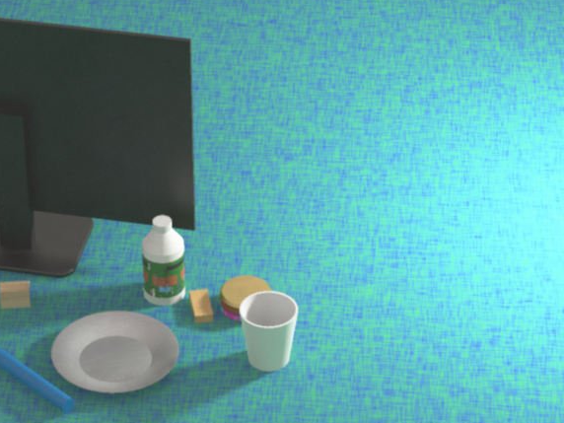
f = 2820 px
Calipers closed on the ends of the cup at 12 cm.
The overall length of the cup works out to 12 cm.
